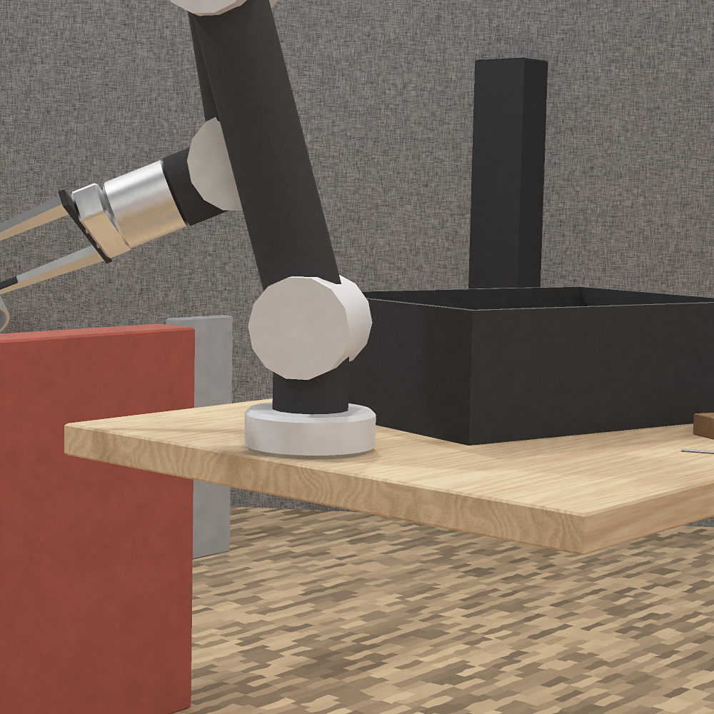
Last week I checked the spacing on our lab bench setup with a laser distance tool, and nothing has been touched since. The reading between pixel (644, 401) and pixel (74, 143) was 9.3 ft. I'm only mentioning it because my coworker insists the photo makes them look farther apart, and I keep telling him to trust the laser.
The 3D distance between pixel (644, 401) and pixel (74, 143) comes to 9.3 ft.
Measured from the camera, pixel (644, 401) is 4 ft away.
